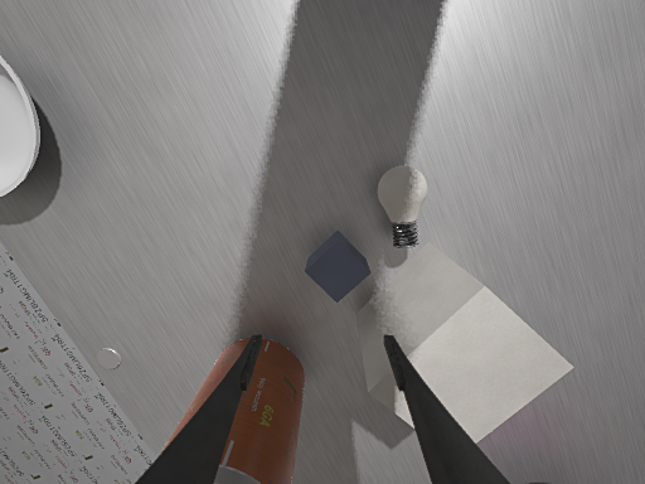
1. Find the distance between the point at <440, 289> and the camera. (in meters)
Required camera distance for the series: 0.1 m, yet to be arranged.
0.16
